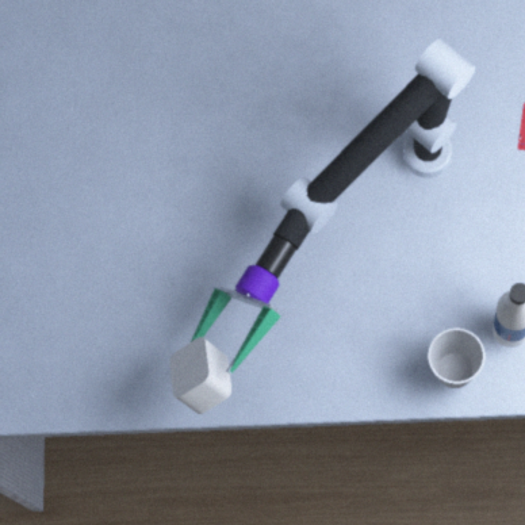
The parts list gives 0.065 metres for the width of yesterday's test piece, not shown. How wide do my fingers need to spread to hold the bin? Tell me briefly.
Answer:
Maybe 0.1 metres.
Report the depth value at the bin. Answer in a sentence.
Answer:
That's 2.45 metres.
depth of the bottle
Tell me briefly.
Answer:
2.46 metres.
